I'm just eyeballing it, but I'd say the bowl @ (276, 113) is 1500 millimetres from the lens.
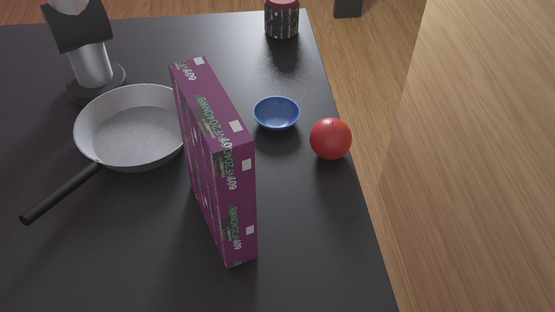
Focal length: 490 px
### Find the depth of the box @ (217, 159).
approximately 611 millimetres

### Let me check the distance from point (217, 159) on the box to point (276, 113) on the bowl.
approximately 467 millimetres

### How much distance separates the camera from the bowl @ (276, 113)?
approximately 1062 millimetres

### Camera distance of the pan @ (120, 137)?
approximately 1005 millimetres

